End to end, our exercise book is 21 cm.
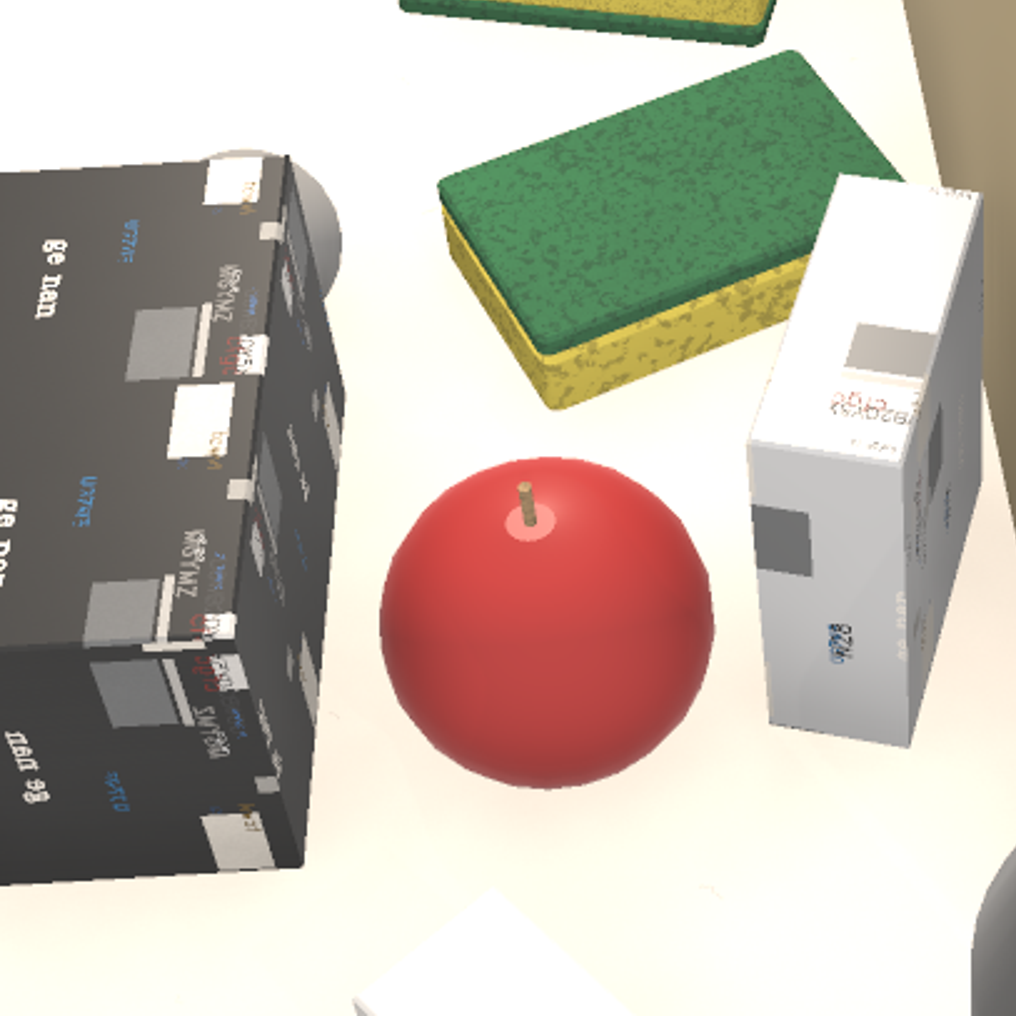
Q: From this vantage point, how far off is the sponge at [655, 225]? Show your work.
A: Actual size ≈ 9.8 cm
Endpoints: (480, 302), (874, 145)
Size in the image = √((874 − 480)² + (302 − 145)²) = 424 px
Focal length ≈ 2860 px
Depth = focal length × actual size ÷ size in the image = 2860 × 9.8 ÷ 424 = 66.1 cm
